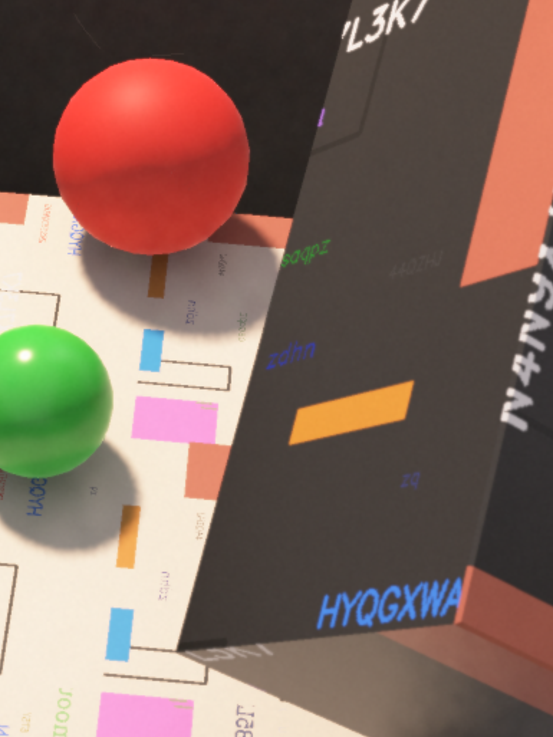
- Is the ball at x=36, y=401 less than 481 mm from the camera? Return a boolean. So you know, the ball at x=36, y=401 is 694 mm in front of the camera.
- false
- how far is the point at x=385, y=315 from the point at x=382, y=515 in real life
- It comes to 60 mm.
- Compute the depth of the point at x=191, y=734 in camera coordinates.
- 661 mm from the camera.
